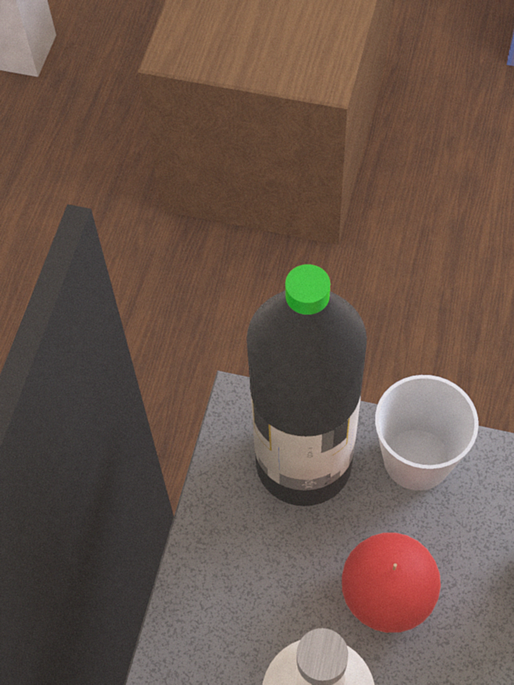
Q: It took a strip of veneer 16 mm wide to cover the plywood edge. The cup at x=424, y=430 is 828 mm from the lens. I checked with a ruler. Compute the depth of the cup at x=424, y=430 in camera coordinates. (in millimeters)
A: 828 mm
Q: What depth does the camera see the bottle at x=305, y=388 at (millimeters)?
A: 644 mm
